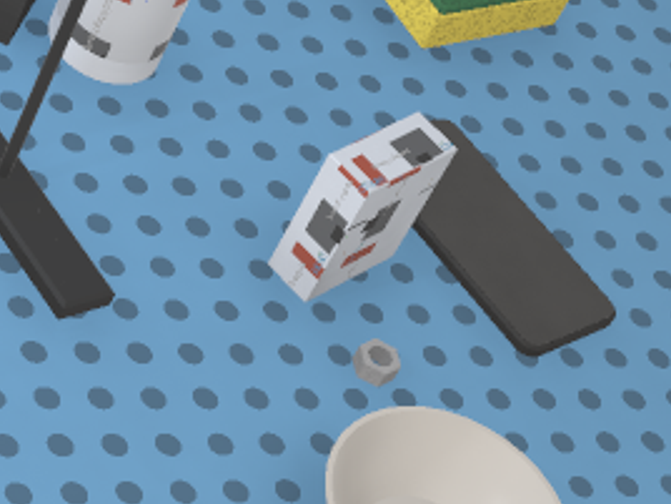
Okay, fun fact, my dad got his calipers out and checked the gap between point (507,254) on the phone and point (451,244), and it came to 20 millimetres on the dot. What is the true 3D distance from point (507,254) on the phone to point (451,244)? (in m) 0.02 m.
